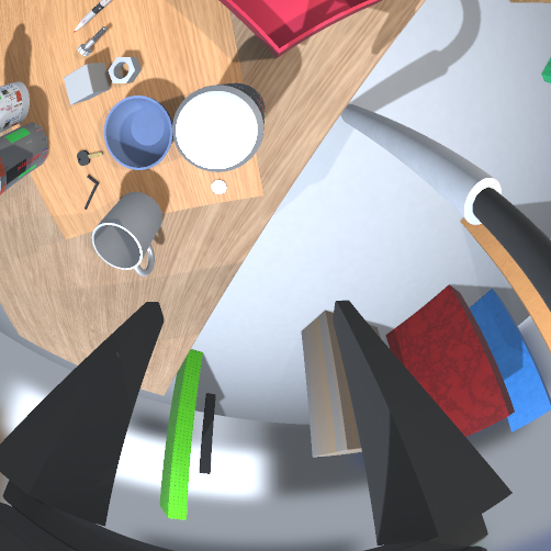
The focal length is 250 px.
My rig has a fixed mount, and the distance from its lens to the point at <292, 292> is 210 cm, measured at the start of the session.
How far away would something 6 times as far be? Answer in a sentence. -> That would be 1260 cm.
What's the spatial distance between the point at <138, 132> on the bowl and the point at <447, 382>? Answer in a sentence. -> The Euclidean distance from the point at <138, 132> on the bowl to the point at <447, 382> measures 261.8 cm.
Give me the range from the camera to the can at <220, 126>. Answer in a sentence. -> The camera sees the can at <220, 126> at a depth of 18.8 cm.
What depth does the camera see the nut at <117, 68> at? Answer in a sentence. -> The depth of the nut at <117, 68> is 22.1 cm.
